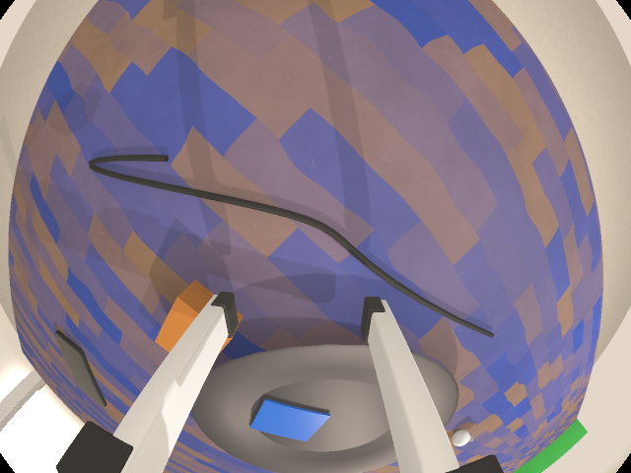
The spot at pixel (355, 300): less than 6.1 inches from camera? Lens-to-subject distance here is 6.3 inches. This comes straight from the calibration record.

no

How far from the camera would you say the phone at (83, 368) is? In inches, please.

That's 7.5 inches.

